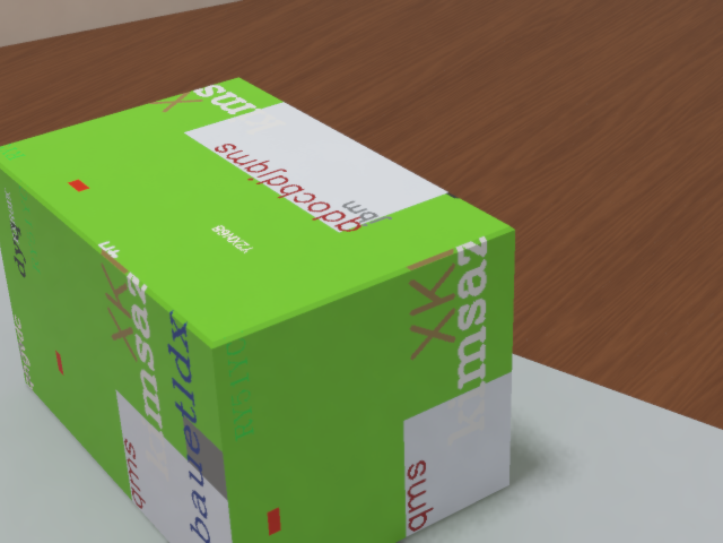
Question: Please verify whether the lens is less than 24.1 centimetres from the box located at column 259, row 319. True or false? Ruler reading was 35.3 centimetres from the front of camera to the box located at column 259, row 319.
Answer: false

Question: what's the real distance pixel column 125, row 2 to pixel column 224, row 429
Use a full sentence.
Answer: Measured in 3D, the distance from pixel column 125, row 2 to pixel column 224, row 429 is 441.9 centimetres.

